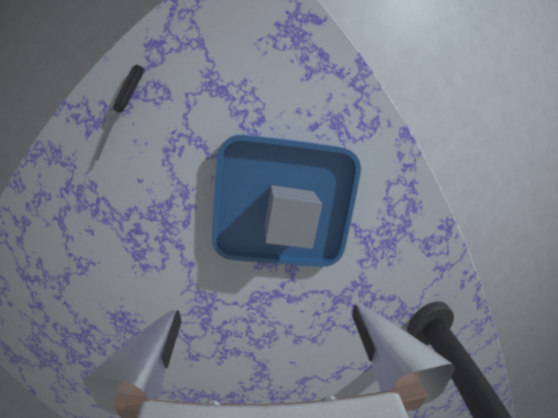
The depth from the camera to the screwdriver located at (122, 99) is 319 mm.
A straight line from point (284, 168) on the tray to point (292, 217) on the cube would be 71 mm long.
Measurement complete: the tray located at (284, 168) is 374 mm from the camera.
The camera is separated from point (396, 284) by 445 mm.
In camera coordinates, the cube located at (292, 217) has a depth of 337 mm.
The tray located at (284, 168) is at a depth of 374 mm.
